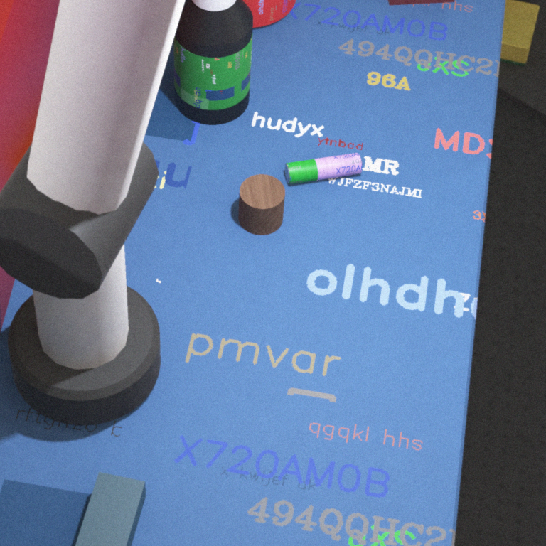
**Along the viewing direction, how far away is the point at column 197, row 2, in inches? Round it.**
36 in

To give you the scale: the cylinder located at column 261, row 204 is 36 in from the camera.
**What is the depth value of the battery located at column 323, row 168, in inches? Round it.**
38 in

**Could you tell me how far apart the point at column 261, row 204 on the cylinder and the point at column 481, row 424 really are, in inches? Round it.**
40 in

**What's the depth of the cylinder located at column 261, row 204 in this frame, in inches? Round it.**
36 in

